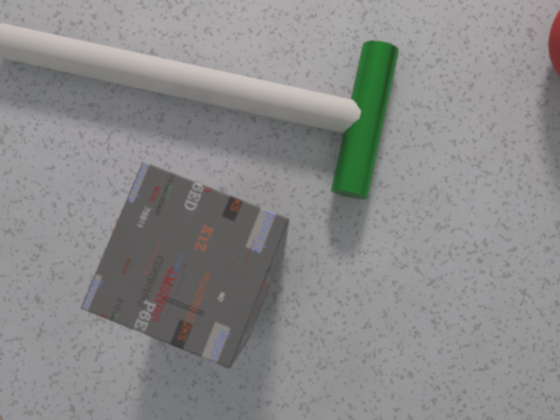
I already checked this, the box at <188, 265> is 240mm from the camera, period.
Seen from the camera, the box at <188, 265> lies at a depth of 240mm.
